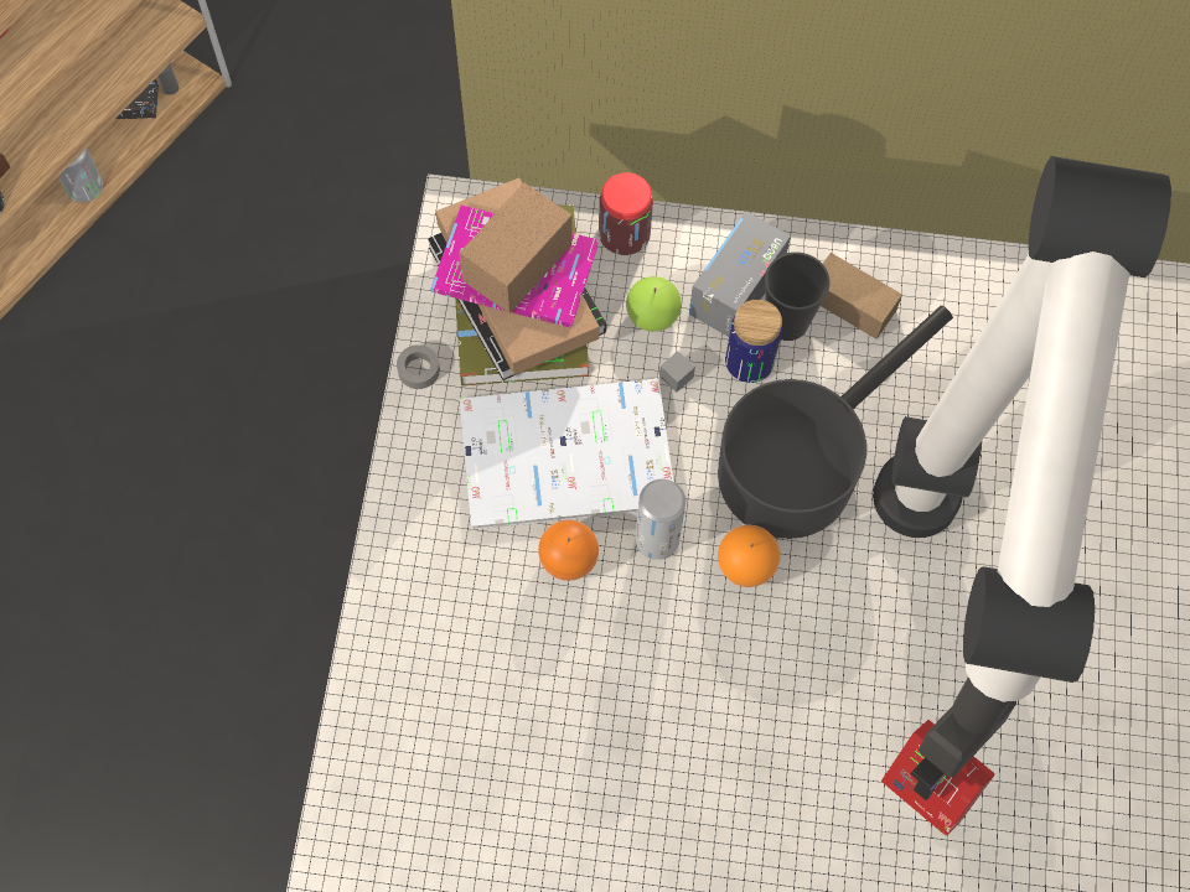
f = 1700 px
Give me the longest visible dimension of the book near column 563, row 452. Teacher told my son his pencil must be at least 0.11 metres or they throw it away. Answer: 0.25 metres
